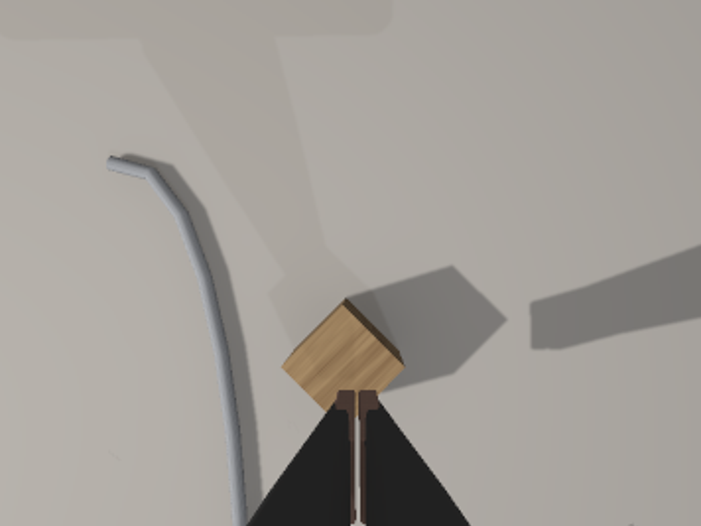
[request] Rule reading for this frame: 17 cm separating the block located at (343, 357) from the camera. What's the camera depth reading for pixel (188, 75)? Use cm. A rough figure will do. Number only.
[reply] 20
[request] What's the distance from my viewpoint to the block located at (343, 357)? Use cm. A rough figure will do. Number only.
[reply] 17
